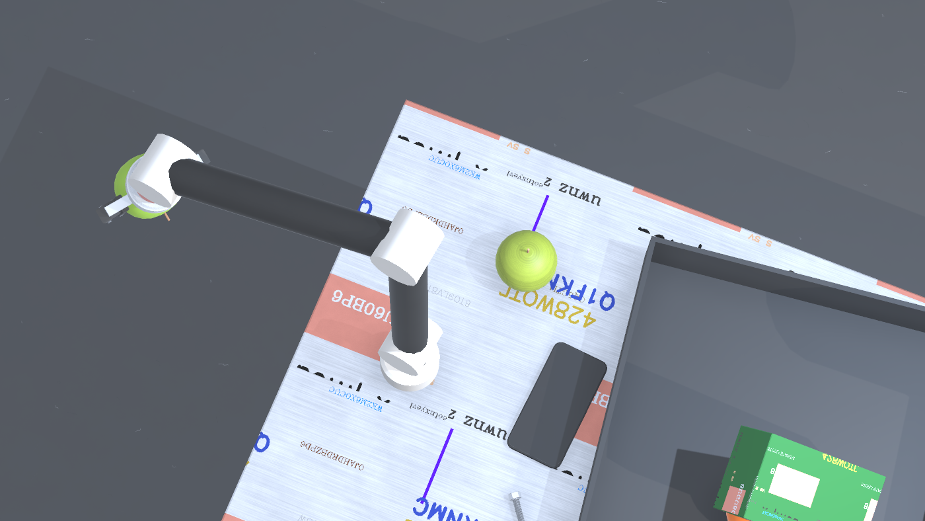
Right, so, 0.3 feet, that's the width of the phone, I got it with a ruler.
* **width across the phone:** 0.3 feet
